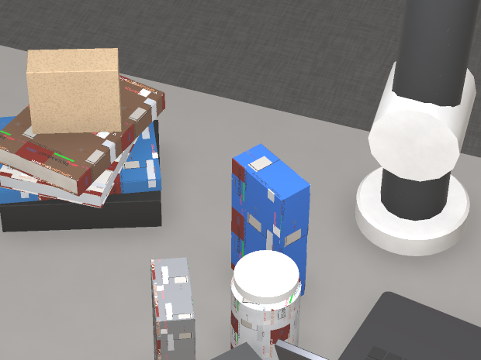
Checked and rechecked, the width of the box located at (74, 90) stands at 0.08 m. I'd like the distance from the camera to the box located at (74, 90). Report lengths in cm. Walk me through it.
True size: about 8.0 cm (given)
Edge pixels: (28, 92), (120, 89)
Size in pixels = sqrt((120 - 28)^2 + (92 - 89)^2) = 92 px
Focal length: about 1570 px
Distance = focal length * true size / size in pixels = 1570 * 8.0 / 92 = 136.5 cm
